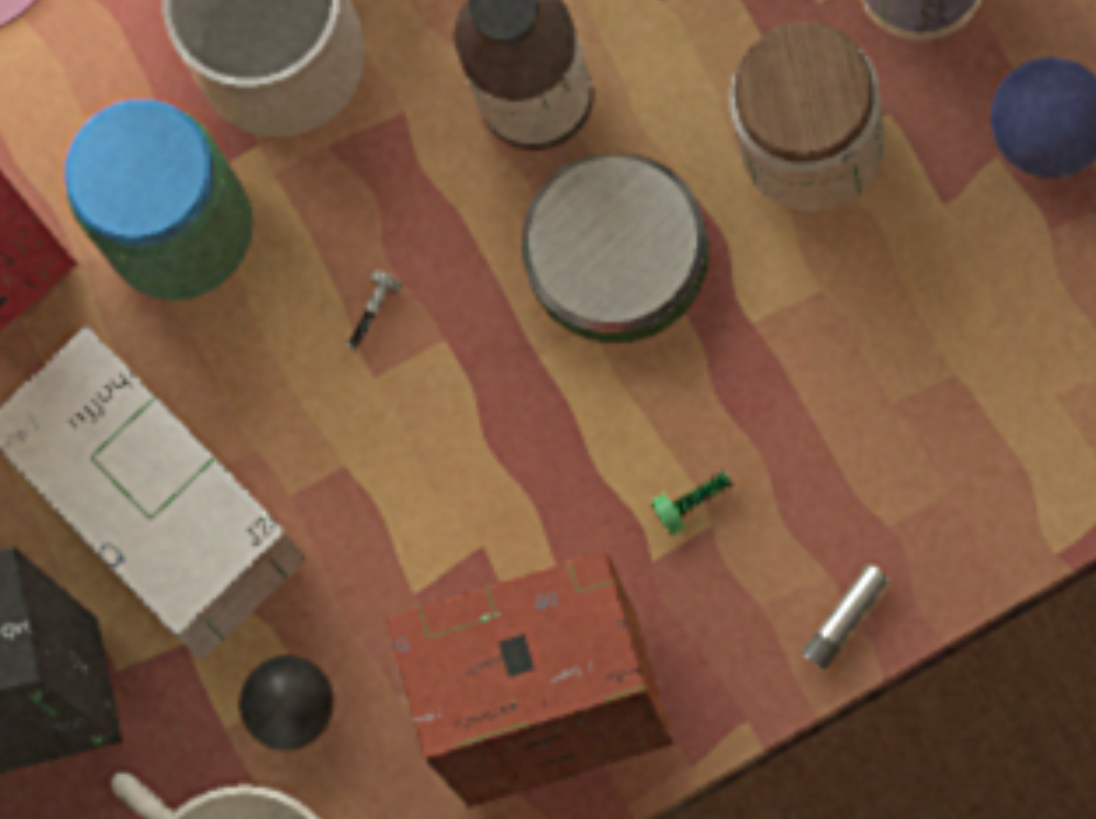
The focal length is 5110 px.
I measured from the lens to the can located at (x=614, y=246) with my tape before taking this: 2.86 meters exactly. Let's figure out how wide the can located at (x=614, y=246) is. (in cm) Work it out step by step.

Distance: about 286.0 cm (given)
Endpoints: (523, 246), (709, 246)
Size in the image = 709 - 523 = 186 px
Actual size = distance * size in the image / focal length = 286.0 * 186 / 5110 = 10.4 cm
